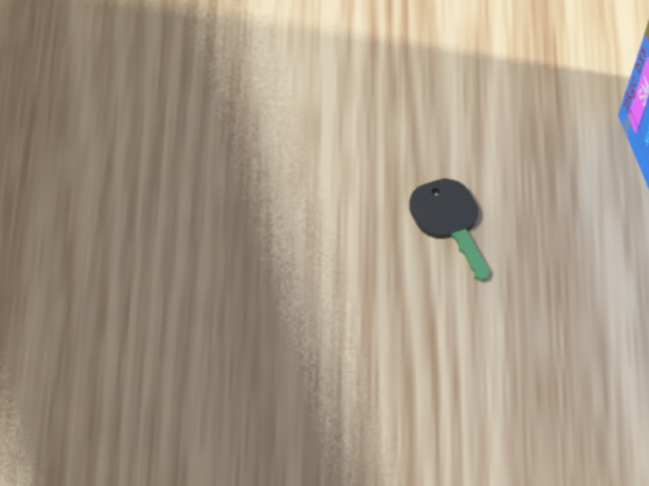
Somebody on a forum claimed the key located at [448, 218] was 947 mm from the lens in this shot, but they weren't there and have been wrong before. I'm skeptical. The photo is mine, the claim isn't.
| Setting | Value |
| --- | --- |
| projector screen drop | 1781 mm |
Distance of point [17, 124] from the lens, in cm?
94.3
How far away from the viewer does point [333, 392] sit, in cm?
87.9
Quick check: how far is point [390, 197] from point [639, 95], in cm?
11.7
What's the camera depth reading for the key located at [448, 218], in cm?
92.8
